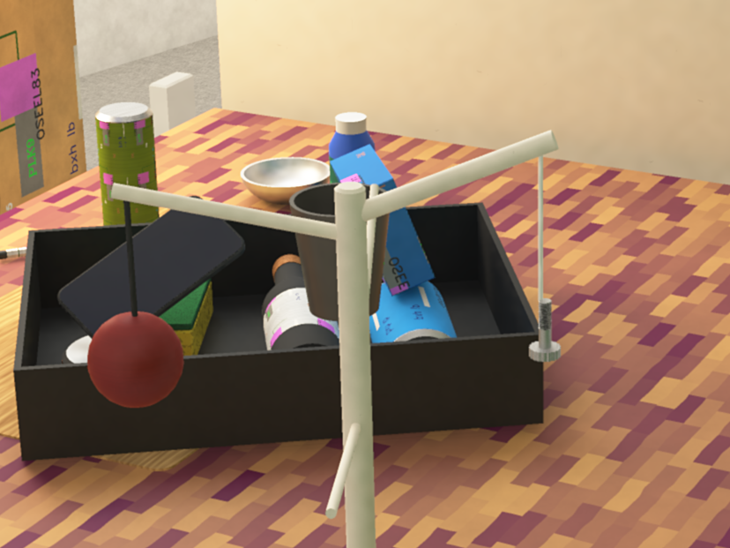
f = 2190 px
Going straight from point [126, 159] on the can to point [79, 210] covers 0.17 m.
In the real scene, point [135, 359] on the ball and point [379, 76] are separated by 1.13 m, point to point.
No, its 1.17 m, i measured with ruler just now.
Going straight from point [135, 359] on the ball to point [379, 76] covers 1.17 m.
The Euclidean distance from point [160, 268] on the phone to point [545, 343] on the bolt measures 0.57 m.
